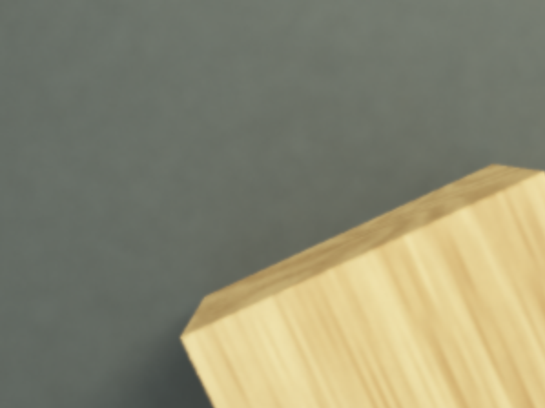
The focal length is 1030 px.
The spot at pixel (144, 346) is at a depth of 7.4 inches.
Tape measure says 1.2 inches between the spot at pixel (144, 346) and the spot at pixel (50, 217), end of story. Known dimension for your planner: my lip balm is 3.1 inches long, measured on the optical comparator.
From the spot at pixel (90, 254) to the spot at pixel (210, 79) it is 1.6 inches.
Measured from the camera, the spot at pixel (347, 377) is 6.1 inches away.
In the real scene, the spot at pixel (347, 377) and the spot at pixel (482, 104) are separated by 2.6 inches, point to point.
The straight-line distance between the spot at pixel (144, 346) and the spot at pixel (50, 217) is 1.2 inches.
